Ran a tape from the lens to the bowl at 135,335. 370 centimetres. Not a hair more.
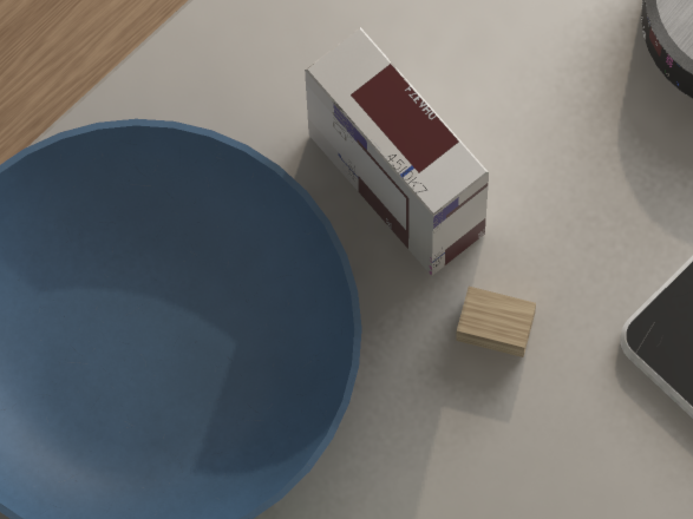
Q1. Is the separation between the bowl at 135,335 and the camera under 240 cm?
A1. no

